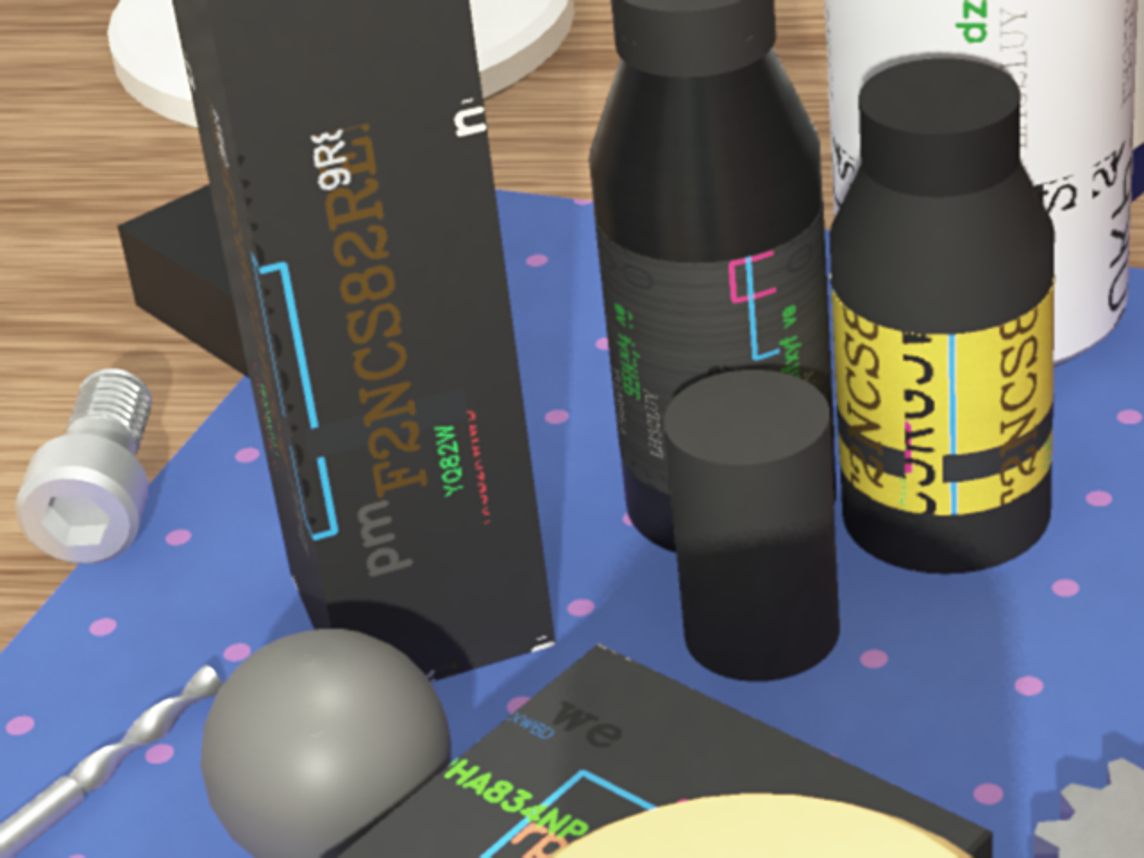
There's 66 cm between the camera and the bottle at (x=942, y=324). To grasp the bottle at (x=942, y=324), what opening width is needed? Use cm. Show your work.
Depth ≈ 66.0 cm (your figure)
Endpoints: (833, 315), (1053, 315)
Apparent size = 1053 − 833 = 220 px
Focal length ≈ 2520 px
True size = depth × apparent size / focal length = 66.0 × 220 / 2520 = 5.8 cm
